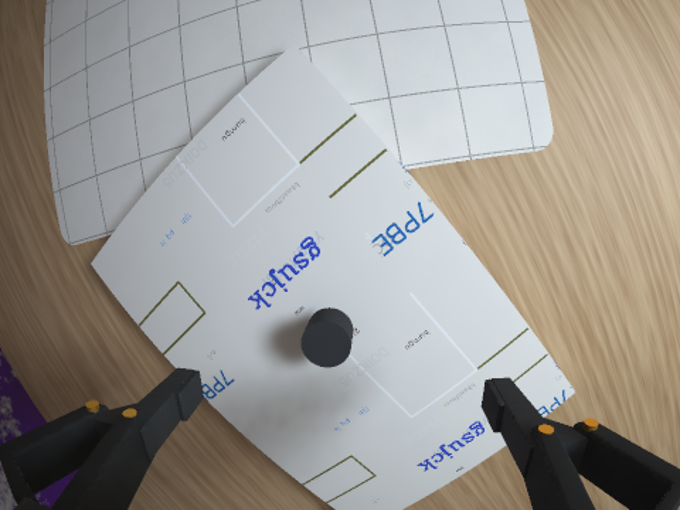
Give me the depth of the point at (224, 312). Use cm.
approx. 18.9 centimeters
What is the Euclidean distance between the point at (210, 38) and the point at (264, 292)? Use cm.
approx. 13.3 centimeters
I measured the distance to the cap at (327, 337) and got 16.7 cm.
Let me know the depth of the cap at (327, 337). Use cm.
16.7 centimeters
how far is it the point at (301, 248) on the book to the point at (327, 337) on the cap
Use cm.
approx. 4.3 centimeters
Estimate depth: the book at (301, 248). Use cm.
approx. 18 centimeters
